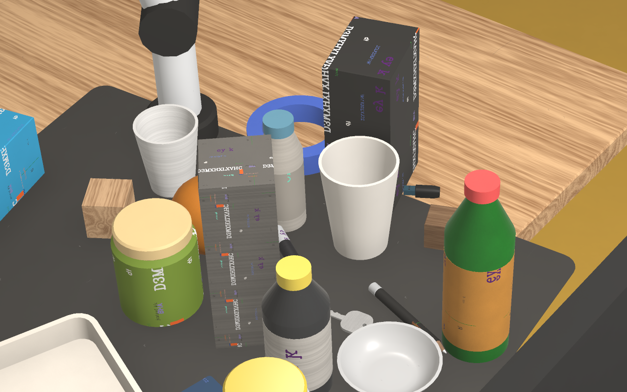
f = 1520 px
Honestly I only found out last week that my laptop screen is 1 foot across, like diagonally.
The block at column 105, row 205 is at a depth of 4.9 feet.
